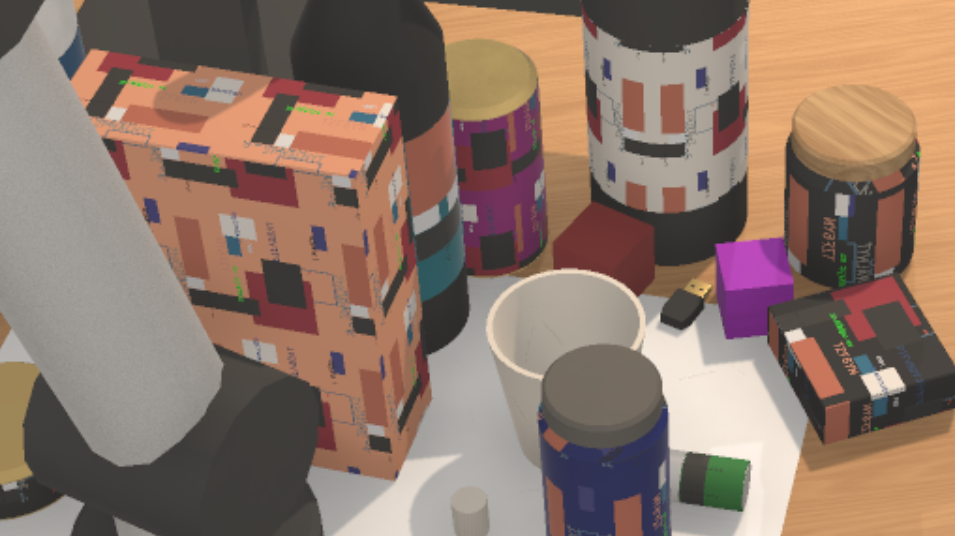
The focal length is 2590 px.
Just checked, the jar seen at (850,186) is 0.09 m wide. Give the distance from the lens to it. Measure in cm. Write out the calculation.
Real size = 9.0 cm (given)
Endpoints: (785, 186), (916, 186)
Apparent size = 916 - 785 = 131 px
Distance = focal length * real size / apparent size = 2590 * 9.0 / 131 = 177.9 cm
